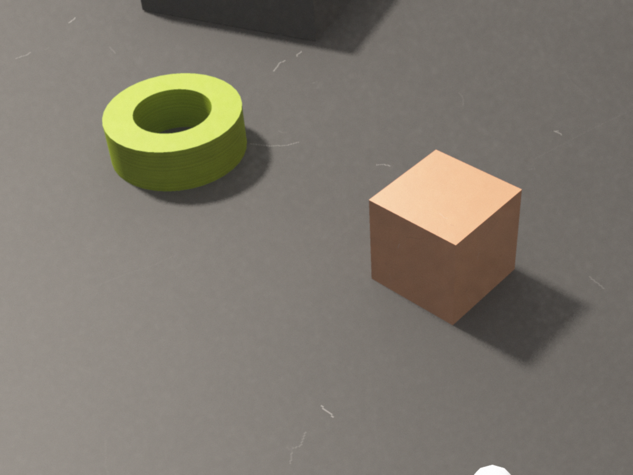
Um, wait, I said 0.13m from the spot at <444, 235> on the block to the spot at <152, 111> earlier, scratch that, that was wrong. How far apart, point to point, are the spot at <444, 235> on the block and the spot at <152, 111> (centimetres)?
They're about 16 cm apart.
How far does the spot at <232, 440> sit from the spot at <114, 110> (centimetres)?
Roughly 16.4 cm.
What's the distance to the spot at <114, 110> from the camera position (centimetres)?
About 41 cm.
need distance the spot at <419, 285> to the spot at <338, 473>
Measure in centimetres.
roughly 7.3 cm
